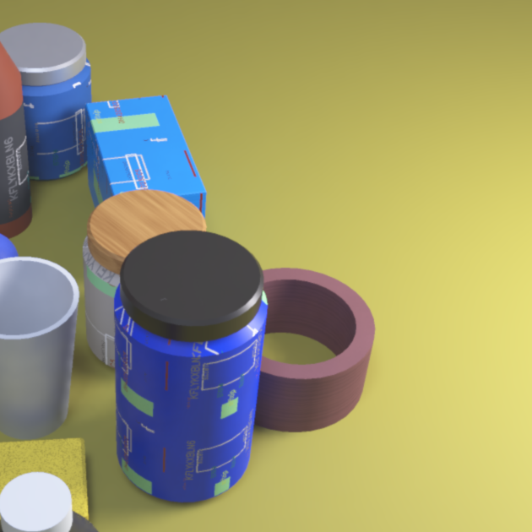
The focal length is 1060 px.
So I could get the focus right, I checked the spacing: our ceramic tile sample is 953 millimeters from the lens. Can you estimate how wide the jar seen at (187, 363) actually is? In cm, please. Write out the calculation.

Distance ≈ 55.2 cm
Edges: (115, 366), (259, 366)
Span in pixels = 259 − 115 = 144 px
Physical span = distance × span in pixels ÷ focal length = 55.2 × 144 ÷ 1060 = 7.5 cm
